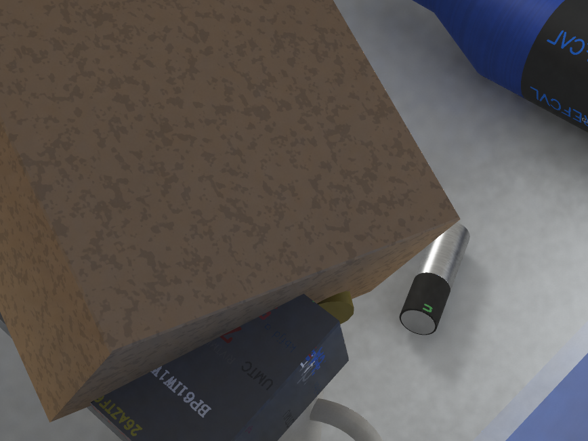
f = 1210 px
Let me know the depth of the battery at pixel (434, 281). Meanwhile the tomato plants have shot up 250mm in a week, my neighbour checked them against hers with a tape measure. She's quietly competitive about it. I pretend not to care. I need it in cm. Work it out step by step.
True size ≈ 2.0 cm
Opposite edges: (417, 270), (452, 283)
Size in the image = √((452 − 417)² + (283 − 270)²) = 37 px
Depth = focal length × true size ÷ size in the image = 1210 × 2.0 ÷ 37 = 65.4 cm
